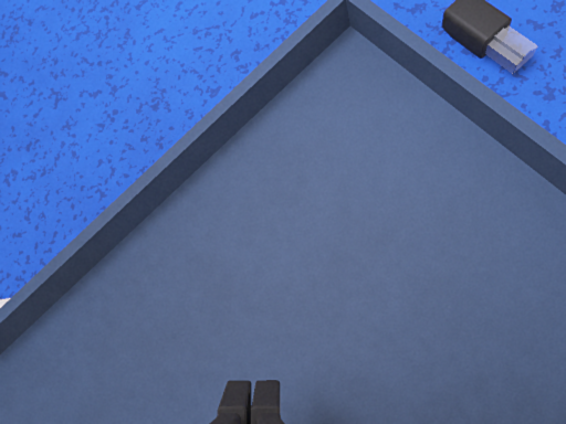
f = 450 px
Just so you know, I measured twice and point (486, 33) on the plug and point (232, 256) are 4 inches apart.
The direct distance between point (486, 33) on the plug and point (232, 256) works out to 4 inches.
